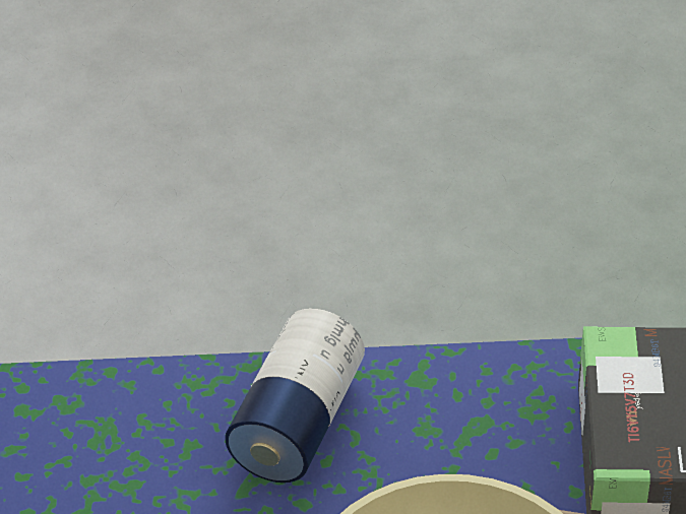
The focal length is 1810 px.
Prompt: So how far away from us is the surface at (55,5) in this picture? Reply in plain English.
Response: The depth of the surface at (55,5) is 229.2 cm.

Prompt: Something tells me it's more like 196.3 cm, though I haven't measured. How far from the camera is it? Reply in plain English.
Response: Seen from the camera, the surface at (55,5) lies at a depth of 229.2 cm.

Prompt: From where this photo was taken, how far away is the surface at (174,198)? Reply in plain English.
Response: Seen from the camera, the surface at (174,198) lies at a depth of 202.3 cm.

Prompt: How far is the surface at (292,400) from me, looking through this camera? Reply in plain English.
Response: The surface at (292,400) has a depth from the camera of 66.1 cm.

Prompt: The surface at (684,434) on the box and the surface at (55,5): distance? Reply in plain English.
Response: A string stretched from the surface at (684,434) on the box to the surface at (55,5) would measure 176.2 cm.

